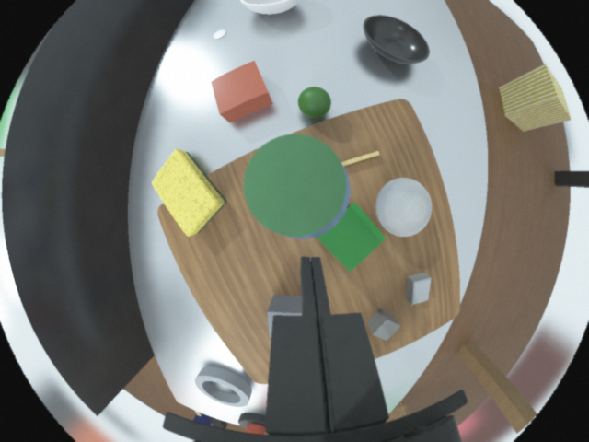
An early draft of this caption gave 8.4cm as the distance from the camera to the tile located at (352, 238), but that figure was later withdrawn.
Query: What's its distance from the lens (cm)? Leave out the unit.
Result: 19.9
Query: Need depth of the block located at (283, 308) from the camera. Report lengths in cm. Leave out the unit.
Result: 18.8
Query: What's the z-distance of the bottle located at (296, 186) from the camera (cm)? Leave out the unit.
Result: 5.4
